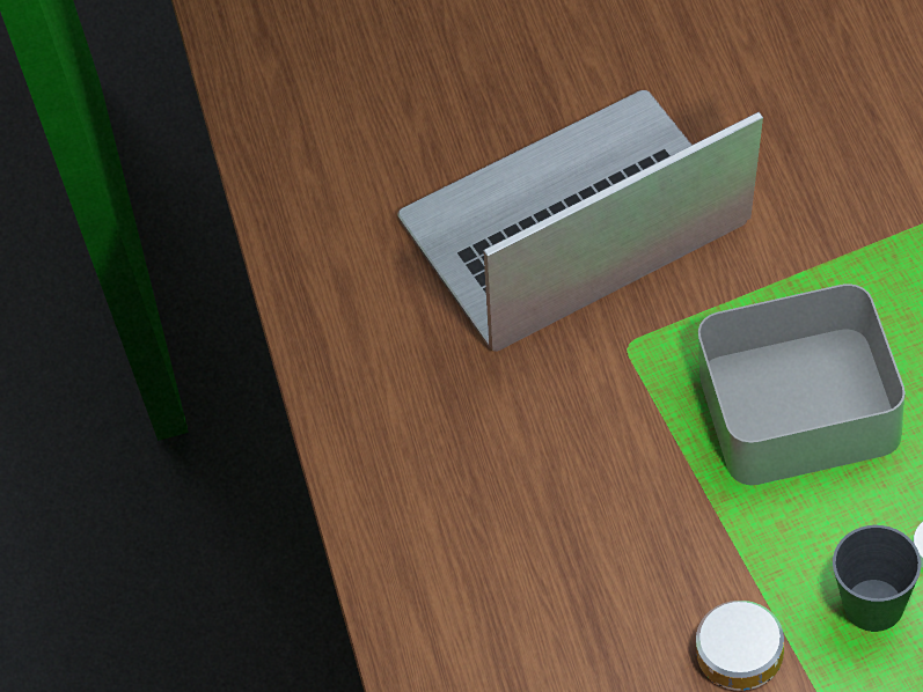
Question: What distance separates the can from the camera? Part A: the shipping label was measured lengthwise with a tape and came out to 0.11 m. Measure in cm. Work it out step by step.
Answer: Real span ≈ 8.4 cm
Edge pixels: (696, 645), (783, 645)
Span in the image = 783 - 696 = 87 px
Focal length ≈ 2600 px
Depth = focal length × real span / span in the image = 2600 × 8.4 / 87 = 251.0 cm
